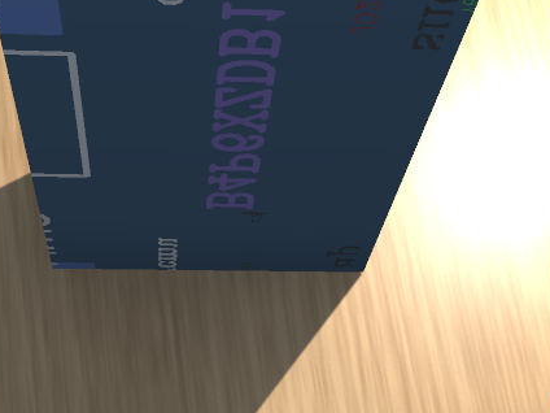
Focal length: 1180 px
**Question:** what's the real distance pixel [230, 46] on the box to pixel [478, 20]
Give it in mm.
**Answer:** 180 mm

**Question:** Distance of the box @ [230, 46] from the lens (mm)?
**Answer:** 245 mm

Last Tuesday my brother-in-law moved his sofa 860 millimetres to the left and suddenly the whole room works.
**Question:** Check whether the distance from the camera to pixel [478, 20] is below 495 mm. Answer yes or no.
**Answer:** yes

